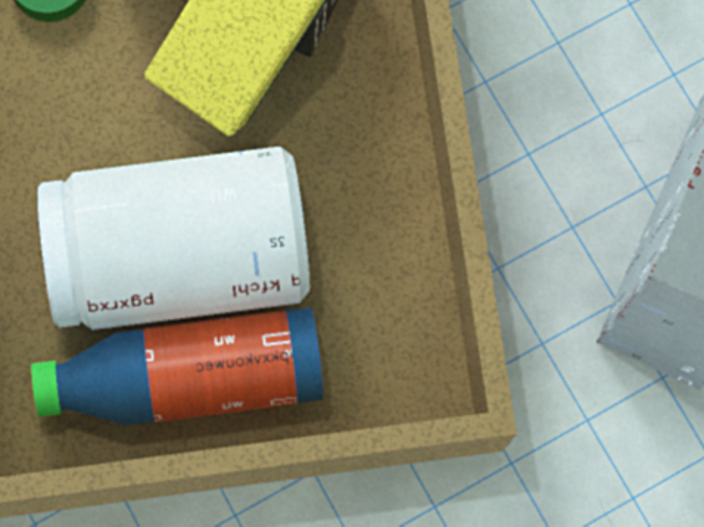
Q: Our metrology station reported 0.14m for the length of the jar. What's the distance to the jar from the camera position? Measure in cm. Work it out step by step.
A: True size ≈ 14.0 cm (from the question)
Opposite edges: (43, 256), (303, 223)
Size in pixels = √((303 - 43)² + (256 - 223)²) = 262 px
Focal length ≈ 2430 px
Depth = focal length × true size / size in pixels = 2430 × 14.0 / 262 = 129.8 cm
